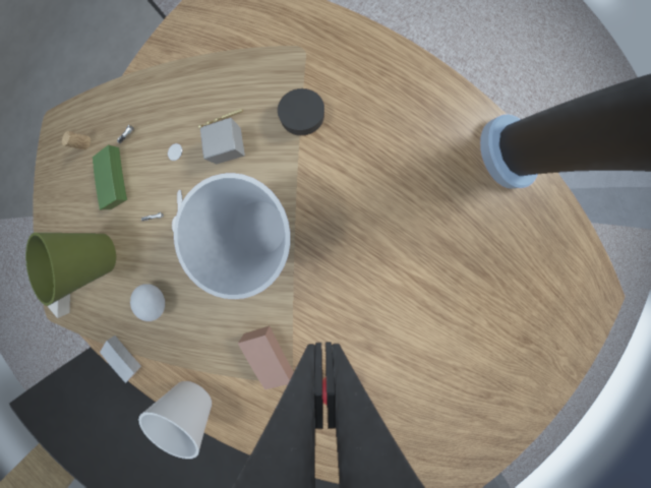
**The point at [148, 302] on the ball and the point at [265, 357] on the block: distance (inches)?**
around 5.5 inches

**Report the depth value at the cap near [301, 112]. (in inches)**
around 8.6 inches

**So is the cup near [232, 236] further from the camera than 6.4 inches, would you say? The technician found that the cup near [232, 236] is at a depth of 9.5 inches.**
yes

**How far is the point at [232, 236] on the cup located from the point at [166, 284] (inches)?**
around 4.3 inches

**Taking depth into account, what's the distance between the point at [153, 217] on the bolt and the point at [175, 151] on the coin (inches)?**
around 3 inches

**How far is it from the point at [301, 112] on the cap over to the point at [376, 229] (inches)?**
around 5.4 inches

